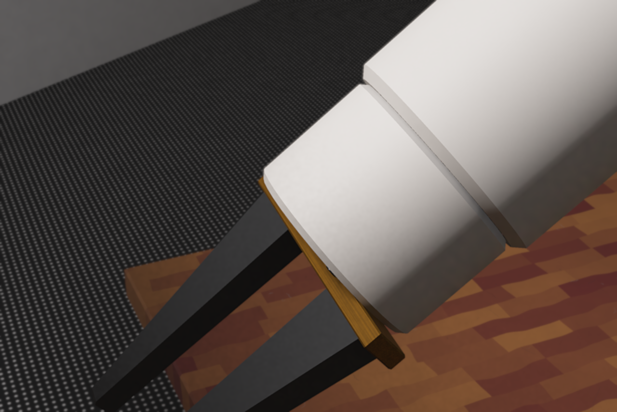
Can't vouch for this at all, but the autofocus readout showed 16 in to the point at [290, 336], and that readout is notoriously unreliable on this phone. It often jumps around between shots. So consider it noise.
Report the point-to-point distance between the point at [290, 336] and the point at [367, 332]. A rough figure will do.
1 in.

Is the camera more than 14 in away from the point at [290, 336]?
No.

